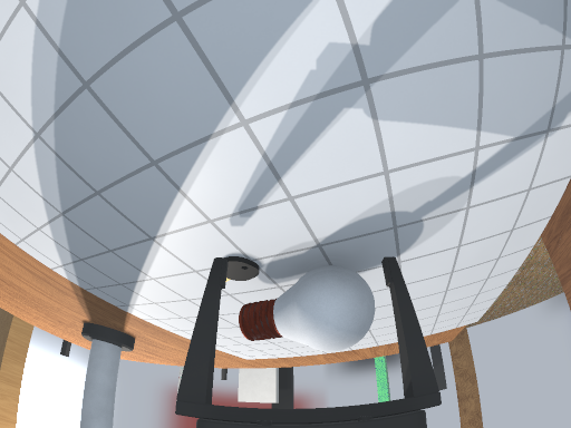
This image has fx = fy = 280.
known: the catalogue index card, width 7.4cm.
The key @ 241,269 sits 16.2cm from the camera.
